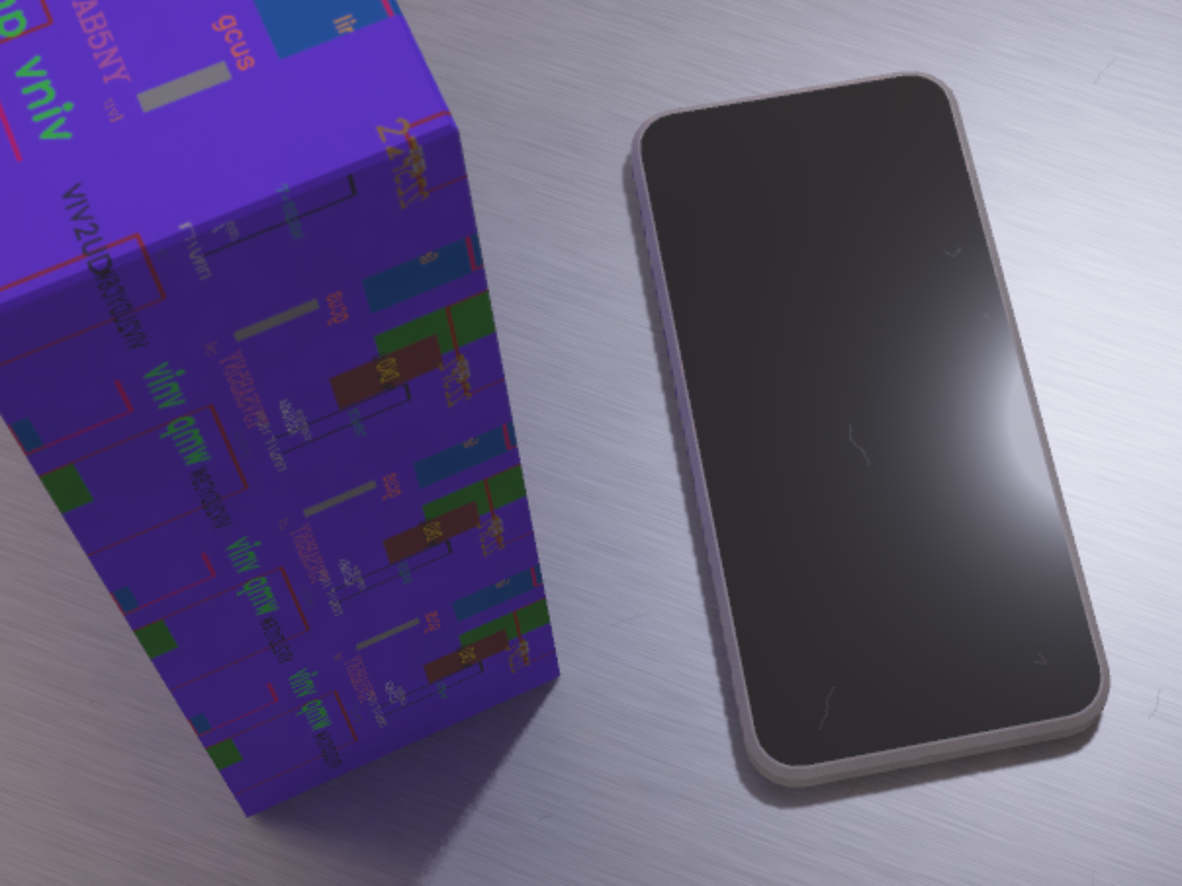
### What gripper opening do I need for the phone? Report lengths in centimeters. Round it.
7

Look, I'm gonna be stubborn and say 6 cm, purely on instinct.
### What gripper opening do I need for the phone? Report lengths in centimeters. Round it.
7

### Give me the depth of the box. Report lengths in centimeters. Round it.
31

